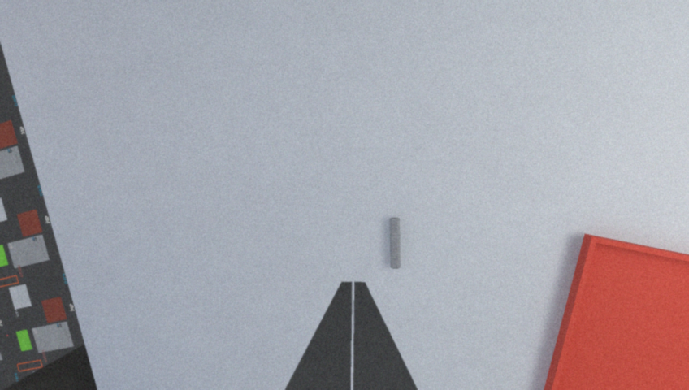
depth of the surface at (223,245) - 35 cm
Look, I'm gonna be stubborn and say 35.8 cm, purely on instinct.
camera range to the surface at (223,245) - 35 cm
